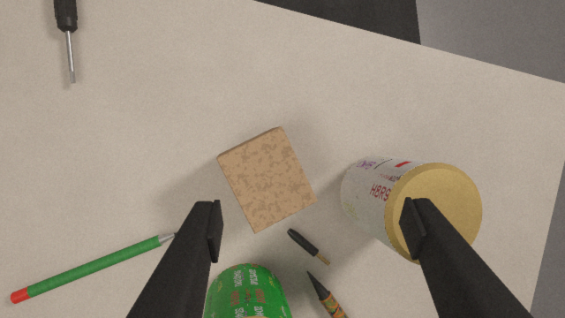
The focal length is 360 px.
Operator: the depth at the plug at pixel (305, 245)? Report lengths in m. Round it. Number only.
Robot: 0.34
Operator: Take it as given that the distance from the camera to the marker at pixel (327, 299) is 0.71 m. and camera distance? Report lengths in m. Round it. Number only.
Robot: 0.71
